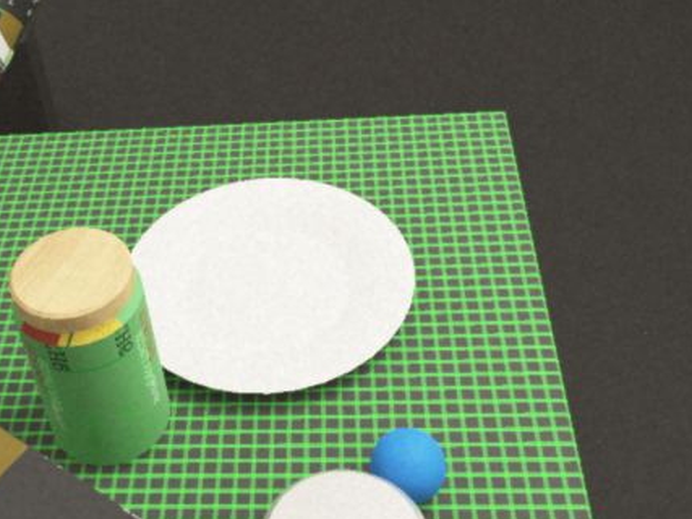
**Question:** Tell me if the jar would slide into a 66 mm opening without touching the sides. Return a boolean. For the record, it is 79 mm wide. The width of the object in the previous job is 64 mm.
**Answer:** false

